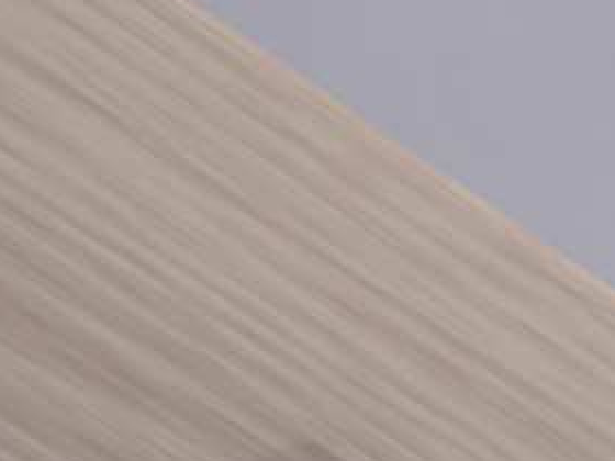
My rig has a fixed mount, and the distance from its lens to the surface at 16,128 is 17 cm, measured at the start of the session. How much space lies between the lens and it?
17 cm.
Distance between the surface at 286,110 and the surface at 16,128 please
About 5 cm.
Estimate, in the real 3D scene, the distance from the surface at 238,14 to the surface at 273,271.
About 94.1 cm.
